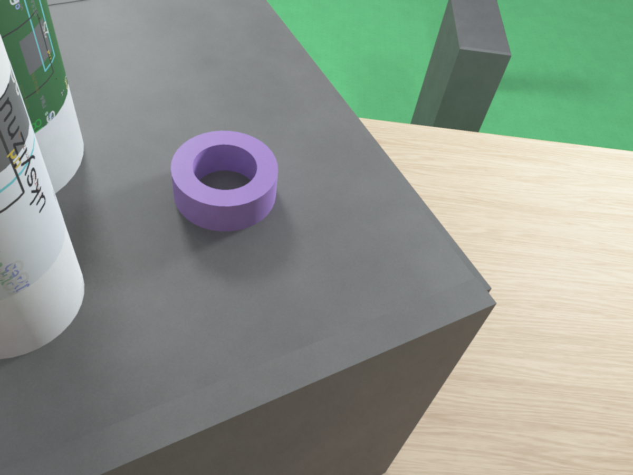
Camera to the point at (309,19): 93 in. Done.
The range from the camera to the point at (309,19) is 93 in.
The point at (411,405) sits 14.1 in from the camera.
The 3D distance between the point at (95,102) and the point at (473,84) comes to 46.8 in.
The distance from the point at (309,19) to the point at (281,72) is 83.6 in.
